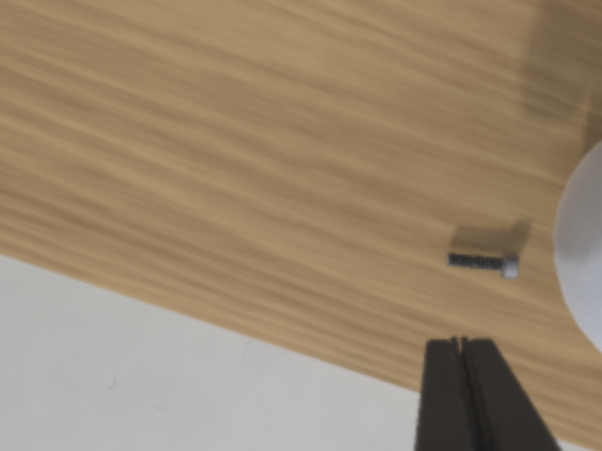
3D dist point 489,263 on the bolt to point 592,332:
1.6 inches.
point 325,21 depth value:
6.1 inches.
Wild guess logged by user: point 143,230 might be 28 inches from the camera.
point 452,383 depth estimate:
4.1 inches.
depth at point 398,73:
6.1 inches.
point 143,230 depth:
6.9 inches.
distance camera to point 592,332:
4.8 inches.
